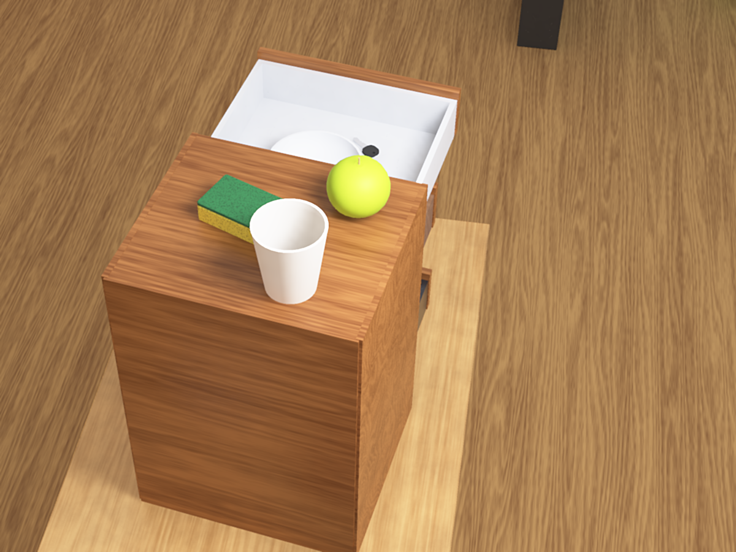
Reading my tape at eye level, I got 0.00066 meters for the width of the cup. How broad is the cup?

That 0.00066 meters doesn't fit this picture. I'd estimate 0.08 meters.

